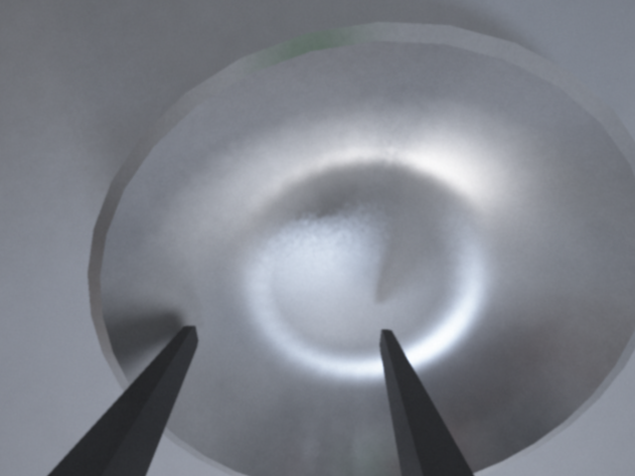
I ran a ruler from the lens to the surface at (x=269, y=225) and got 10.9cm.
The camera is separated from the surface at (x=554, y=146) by 7.8cm.
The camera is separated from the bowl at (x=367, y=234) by 11.1cm.
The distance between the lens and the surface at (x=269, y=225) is 10.9cm.
